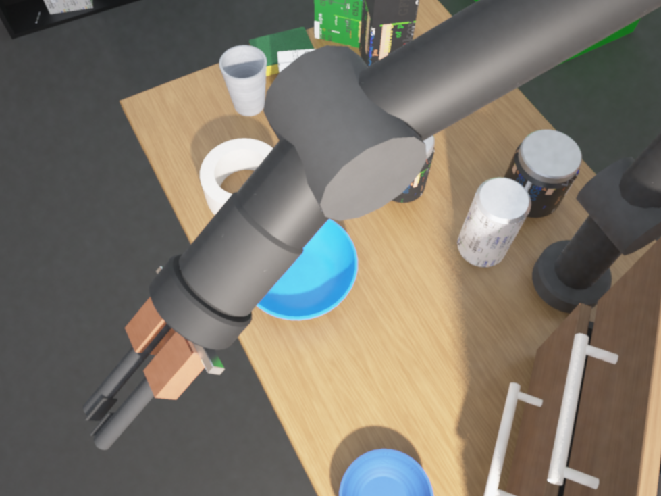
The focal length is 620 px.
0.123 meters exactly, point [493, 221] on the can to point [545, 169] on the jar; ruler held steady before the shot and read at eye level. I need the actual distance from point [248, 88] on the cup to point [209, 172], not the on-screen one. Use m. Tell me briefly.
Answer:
I get 0.142 meters.
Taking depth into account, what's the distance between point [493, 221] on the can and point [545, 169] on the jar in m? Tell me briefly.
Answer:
You said it's 0.123 meters.
